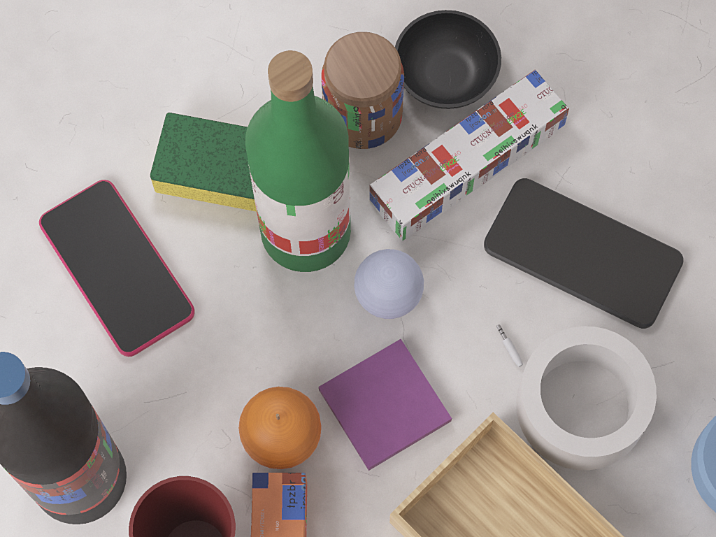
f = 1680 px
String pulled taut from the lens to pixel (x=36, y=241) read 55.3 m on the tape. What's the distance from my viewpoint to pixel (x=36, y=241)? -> That 55.3 m doesn't fit this picture. I'd estimate 55.3 inches.
